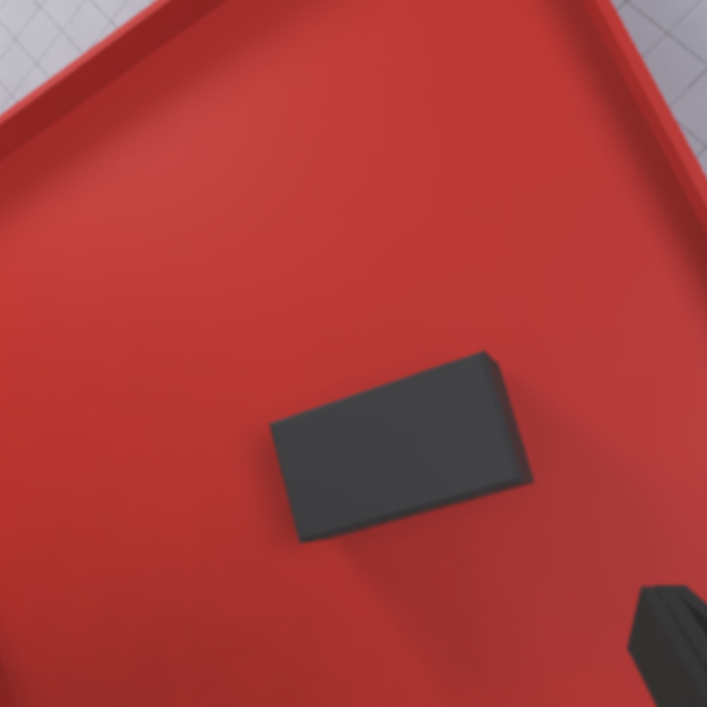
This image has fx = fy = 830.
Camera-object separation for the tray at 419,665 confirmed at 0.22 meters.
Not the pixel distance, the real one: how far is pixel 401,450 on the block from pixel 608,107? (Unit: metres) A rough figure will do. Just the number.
0.1
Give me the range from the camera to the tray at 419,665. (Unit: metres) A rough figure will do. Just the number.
0.22
